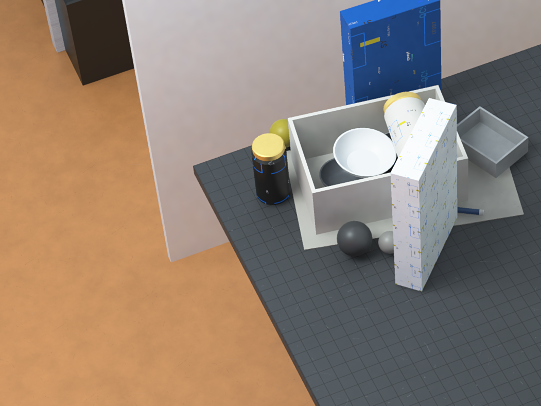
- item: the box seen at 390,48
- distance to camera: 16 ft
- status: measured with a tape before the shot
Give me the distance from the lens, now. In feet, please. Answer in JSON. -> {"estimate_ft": 16}
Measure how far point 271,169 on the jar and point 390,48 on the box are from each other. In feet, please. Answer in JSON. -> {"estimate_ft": 1.4}
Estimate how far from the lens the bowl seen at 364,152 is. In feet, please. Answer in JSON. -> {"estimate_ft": 16.1}
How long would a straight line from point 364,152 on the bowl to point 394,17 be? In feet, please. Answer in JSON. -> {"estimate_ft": 1.1}
